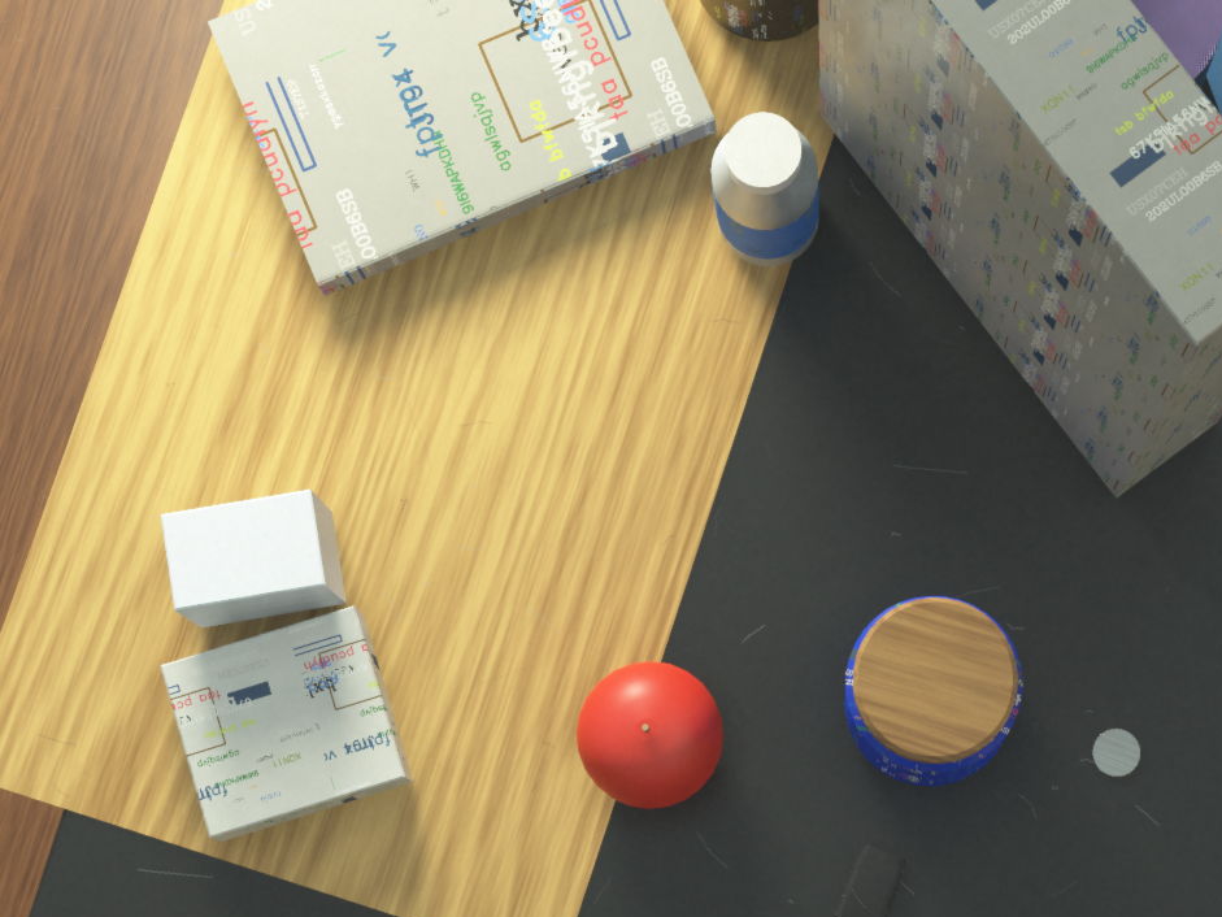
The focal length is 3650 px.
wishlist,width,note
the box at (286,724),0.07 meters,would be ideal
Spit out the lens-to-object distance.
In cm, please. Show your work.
Physical size ~ 8.5 cm
Edge pixels: (185, 755), (386, 693)
Apparent size = sqrt((386 - 185)**2 + (755 - 693)**2) = 210 px
Distance = focal length * physical size / apparent size = 3650 * 8.5 / 210 = 147.7 cm
